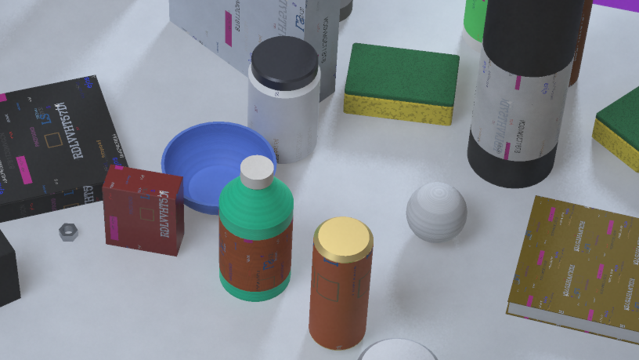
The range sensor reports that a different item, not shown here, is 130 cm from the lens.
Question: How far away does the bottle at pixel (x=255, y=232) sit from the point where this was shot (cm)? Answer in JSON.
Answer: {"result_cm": 174}

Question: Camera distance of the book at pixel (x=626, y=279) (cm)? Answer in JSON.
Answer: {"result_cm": 183}

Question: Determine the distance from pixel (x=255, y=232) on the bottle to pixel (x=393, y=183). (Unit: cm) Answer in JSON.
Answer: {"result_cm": 23}

